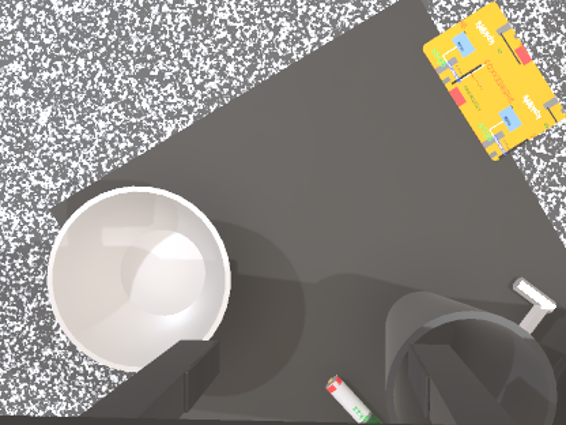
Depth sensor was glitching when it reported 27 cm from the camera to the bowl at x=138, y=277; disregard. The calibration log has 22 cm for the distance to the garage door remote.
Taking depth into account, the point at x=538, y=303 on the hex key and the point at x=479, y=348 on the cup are 6 cm apart.
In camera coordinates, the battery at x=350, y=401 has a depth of 26 cm.
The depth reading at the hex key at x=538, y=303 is 24 cm.
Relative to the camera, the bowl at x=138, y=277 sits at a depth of 28 cm.
